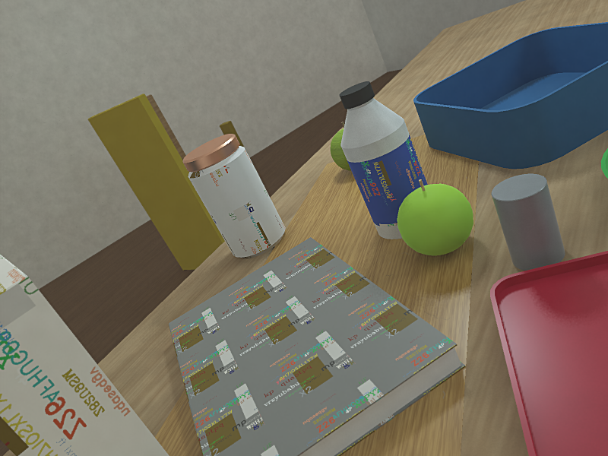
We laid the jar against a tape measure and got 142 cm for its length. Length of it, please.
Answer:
142 cm can't be right. It looks like about 142 mm.
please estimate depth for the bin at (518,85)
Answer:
710 mm
